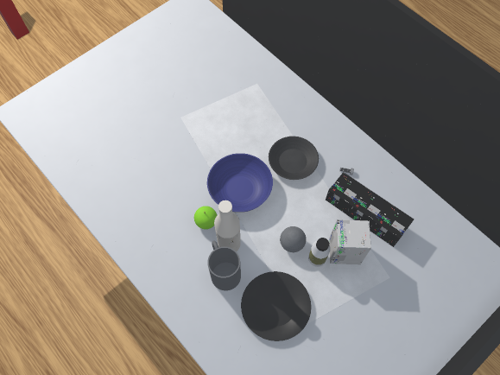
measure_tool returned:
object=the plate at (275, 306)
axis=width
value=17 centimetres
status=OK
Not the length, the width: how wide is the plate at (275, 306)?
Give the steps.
Actual size ≈ 17.0 cm (given)
There's nothing to calculate: the width is 17.0 cm.
